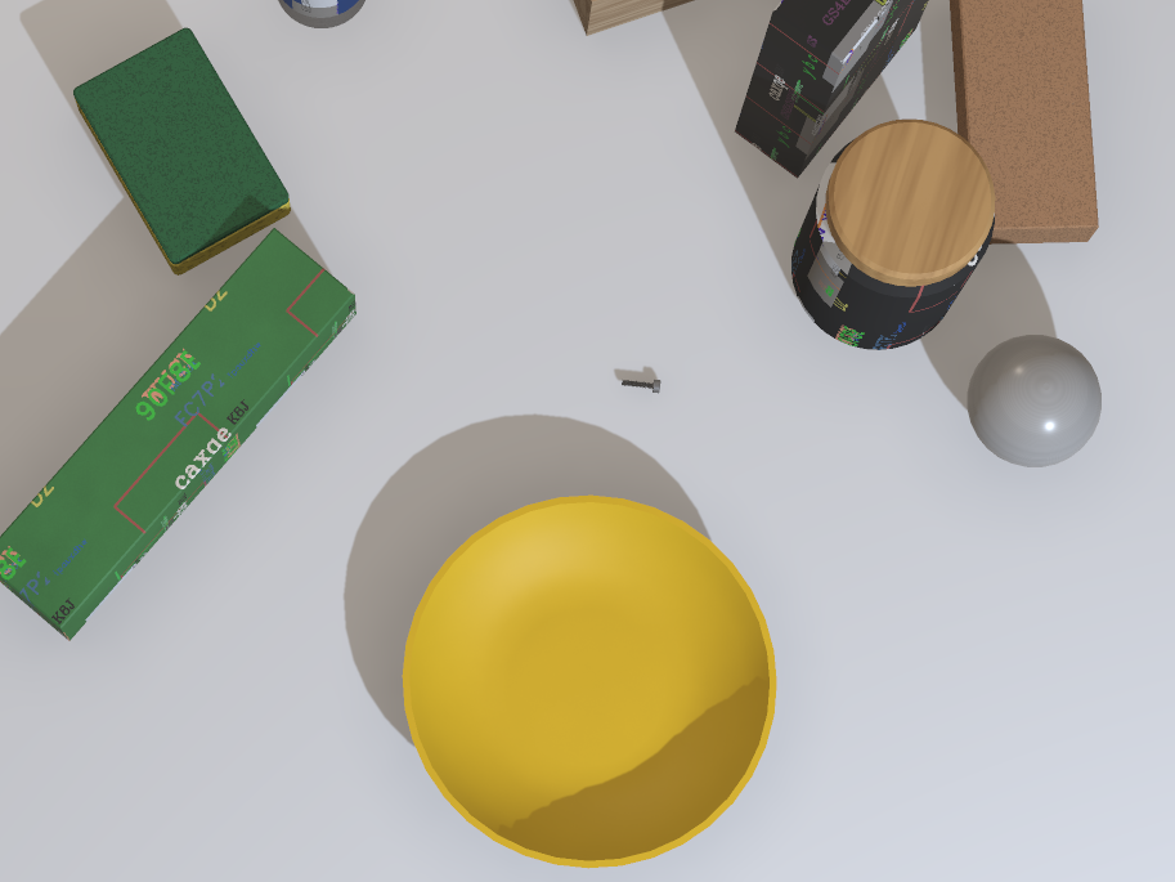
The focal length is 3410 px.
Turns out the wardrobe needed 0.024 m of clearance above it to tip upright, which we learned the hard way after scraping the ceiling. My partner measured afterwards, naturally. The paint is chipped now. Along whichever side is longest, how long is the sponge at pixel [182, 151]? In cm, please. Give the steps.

Distance from the camera ~ 148.2 cm
Opposite edges: (128, 58), (236, 242)
Apparent size = sqrt((236 - 128)**2 + (242 - 58)**2) = 213 px
Physical size = distance from the camera * apparent size / focal length = 148.2 * 213 / 3410 = 9.3 cm
